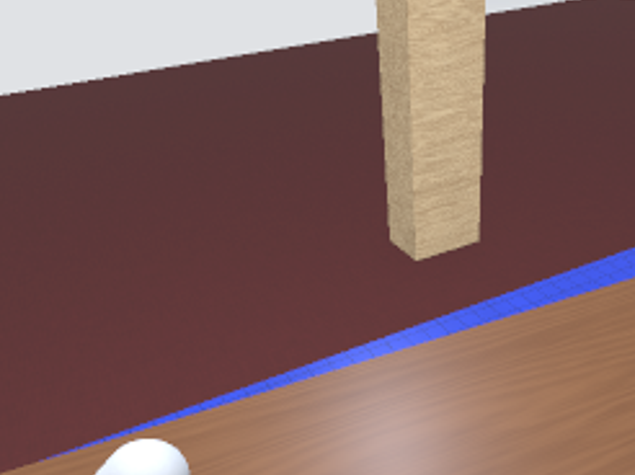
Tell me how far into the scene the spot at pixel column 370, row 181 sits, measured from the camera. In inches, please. Approximately 98.4 in
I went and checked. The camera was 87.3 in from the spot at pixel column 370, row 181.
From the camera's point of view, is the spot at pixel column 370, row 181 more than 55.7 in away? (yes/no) Yes
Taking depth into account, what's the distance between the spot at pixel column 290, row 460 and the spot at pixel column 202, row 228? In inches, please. Approximately 71.7 in
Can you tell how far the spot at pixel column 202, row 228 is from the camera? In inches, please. Approximately 79.7 in
